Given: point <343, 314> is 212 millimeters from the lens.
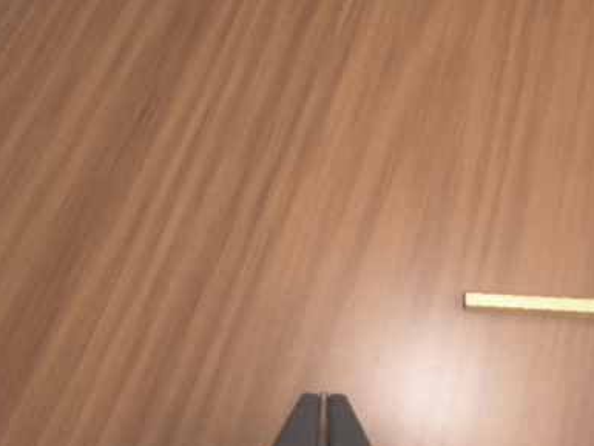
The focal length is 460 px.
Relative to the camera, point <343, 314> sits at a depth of 212 millimeters.
